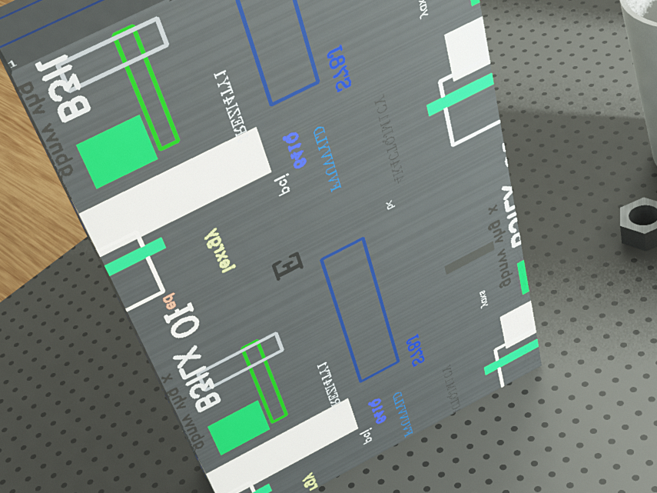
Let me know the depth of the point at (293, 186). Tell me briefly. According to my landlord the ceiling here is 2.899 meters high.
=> Looks like 0.496 meters.
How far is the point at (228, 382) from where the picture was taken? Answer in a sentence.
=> It's 0.54 meters away.
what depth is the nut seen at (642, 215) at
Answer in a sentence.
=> The camera is 0.687 meters from the nut seen at (642, 215).
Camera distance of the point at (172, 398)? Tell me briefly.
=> Roughly 0.53 meters.
